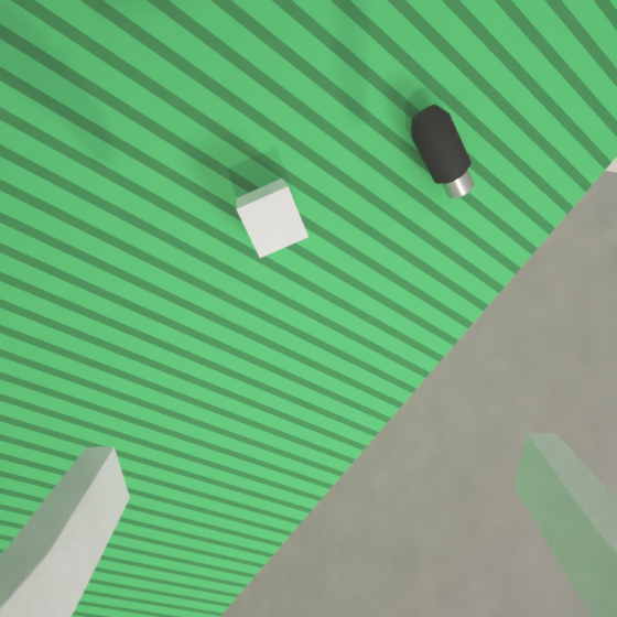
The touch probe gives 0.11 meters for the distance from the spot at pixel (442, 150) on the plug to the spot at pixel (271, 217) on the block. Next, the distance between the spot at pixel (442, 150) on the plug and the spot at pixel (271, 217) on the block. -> 0.11 meters
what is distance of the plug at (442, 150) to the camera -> 0.236 meters
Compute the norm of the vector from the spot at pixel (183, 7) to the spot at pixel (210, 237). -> 0.123 meters
